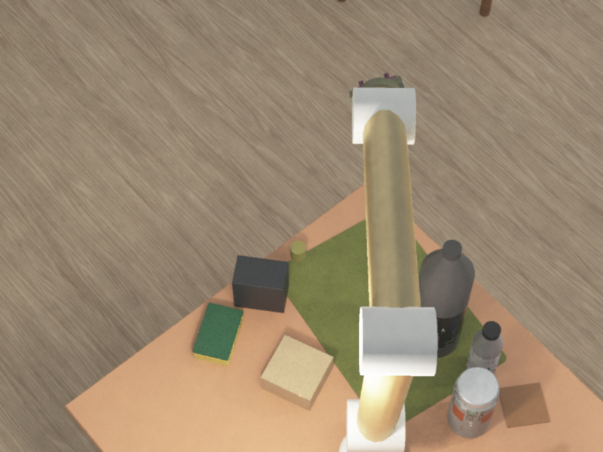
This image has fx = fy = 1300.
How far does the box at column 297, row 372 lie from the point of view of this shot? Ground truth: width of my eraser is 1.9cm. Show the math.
Real size ~ 9.8 cm
Endpoints: (271, 360), (322, 384)
Size in pixels = sqrt((322 - 271)**2 + (384 - 360)**2) = 56 px
Distance = focal length * real size / size in pixels = 1300 * 9.8 / 56 = 227.5 cm
